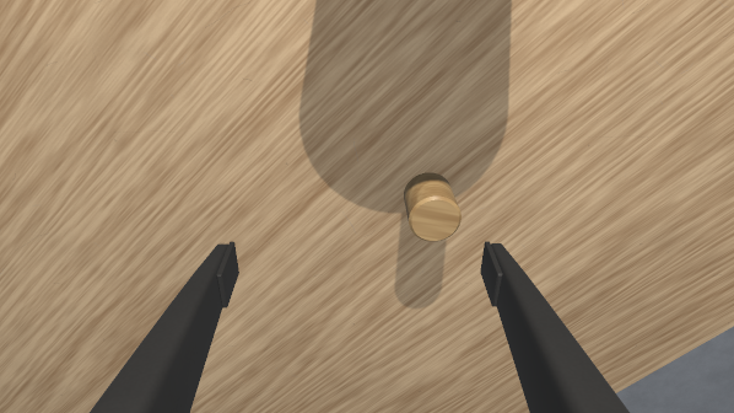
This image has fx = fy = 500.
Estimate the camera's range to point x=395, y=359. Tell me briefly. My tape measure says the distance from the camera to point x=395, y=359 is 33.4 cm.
The camera sees point x=395, y=359 at a depth of 33.4 cm.
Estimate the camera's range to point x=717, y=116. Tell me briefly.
The distance between the lens and point x=717, y=116 is 25.8 cm.
